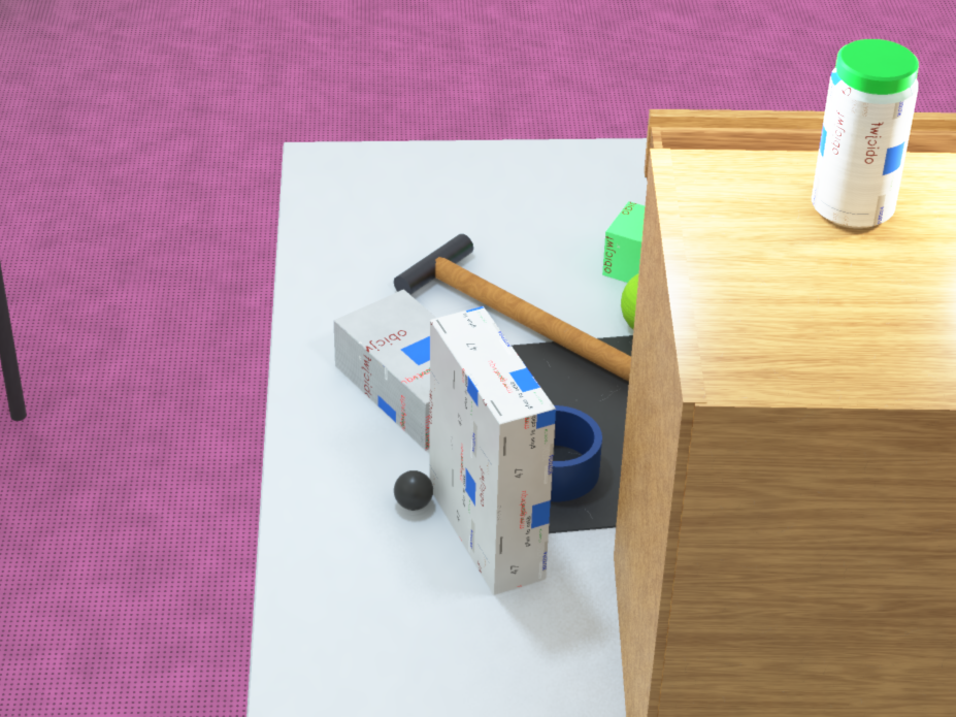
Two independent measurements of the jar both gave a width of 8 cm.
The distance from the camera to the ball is 241 cm.
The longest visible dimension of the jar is 18 cm.
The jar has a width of 8 cm.
